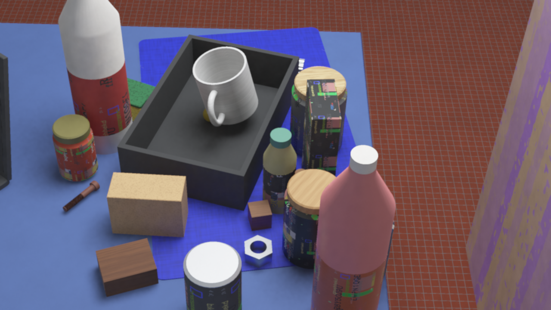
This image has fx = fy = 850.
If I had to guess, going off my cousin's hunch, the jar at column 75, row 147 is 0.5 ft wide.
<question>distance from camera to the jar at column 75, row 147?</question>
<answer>About 4.2 ft.</answer>
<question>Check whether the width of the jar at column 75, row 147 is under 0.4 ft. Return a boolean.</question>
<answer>True</answer>
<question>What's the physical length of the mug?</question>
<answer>About 0.4 ft.</answer>
